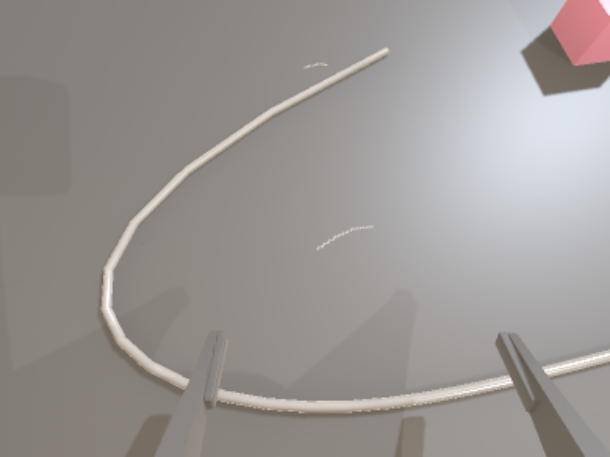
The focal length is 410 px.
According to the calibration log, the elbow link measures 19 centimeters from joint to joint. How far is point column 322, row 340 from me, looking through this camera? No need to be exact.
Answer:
14 centimeters.
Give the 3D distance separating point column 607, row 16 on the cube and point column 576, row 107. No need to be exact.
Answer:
4 centimeters.
